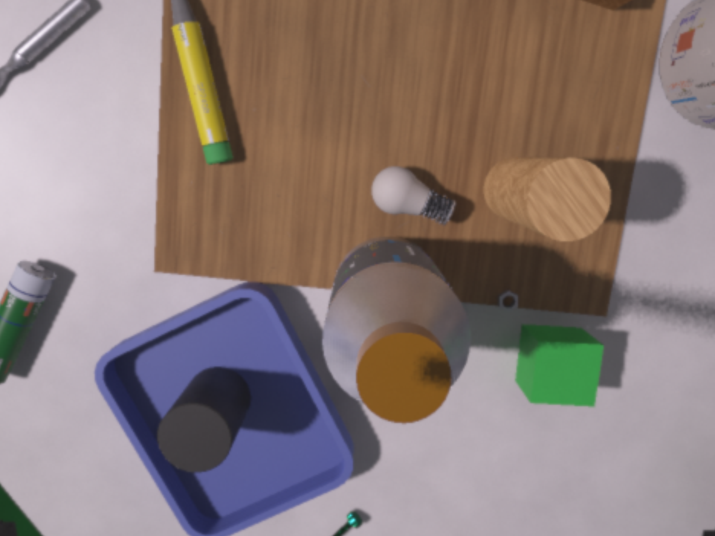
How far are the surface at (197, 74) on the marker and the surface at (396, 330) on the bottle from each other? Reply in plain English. Between the surface at (197, 74) on the marker and the surface at (396, 330) on the bottle, the distance is 174 millimetres.
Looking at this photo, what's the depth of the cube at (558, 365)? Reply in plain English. The cube at (558, 365) is at a depth of 305 millimetres.
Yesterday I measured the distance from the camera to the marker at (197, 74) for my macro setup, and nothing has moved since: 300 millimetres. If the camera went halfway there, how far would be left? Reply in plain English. Going by the figure you gave, it's 150 millimetres.
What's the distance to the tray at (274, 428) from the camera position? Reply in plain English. The depth at the tray at (274, 428) is 341 millimetres.
